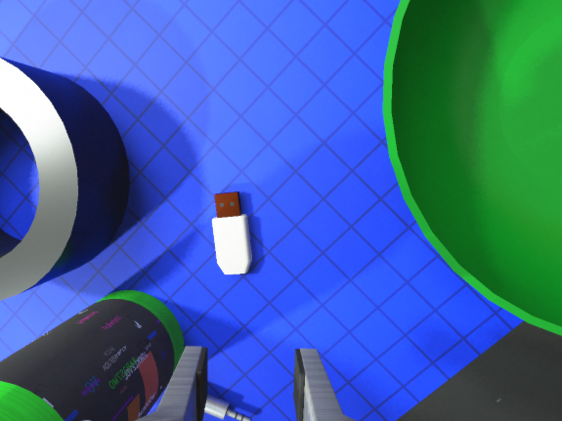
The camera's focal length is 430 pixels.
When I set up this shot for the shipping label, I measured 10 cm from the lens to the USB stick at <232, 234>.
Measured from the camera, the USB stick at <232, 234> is 10 cm away.
